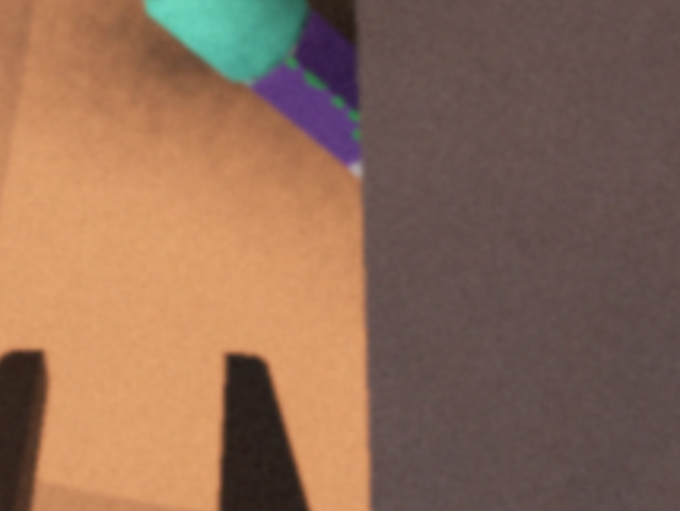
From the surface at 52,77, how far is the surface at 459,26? 5.1 cm
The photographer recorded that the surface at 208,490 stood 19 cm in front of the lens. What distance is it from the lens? 19 cm
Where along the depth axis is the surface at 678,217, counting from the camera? 7.6 cm
